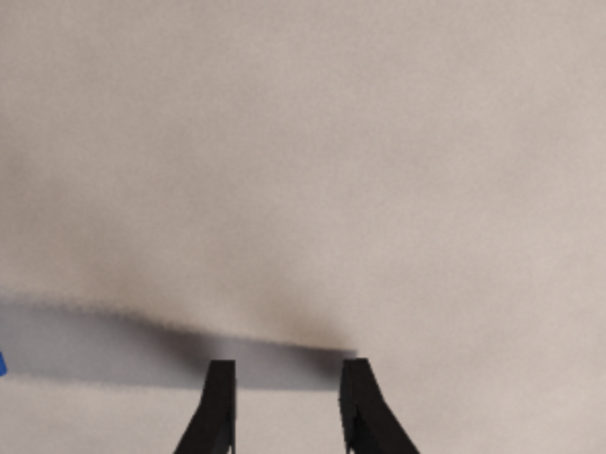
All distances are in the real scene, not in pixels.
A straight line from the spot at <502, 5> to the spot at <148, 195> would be 9 cm long.
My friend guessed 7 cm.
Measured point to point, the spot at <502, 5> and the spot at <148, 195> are 9 cm apart.
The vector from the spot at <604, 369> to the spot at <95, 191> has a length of 16 cm.
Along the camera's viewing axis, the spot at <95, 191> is 13 cm out.
